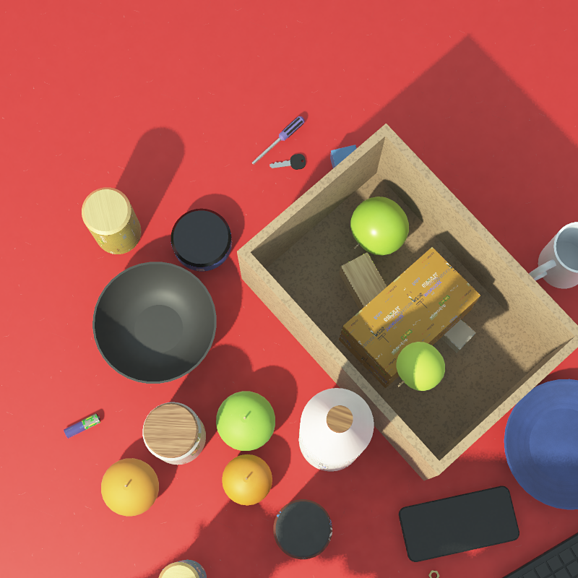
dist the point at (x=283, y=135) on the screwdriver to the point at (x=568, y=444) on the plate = 1.9 ft
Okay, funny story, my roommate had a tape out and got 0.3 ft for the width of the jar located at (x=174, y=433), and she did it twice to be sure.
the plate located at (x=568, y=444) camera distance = 5.7 ft
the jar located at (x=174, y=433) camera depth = 5.3 ft
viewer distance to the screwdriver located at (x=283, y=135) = 6 ft
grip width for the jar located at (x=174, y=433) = 0.3 ft
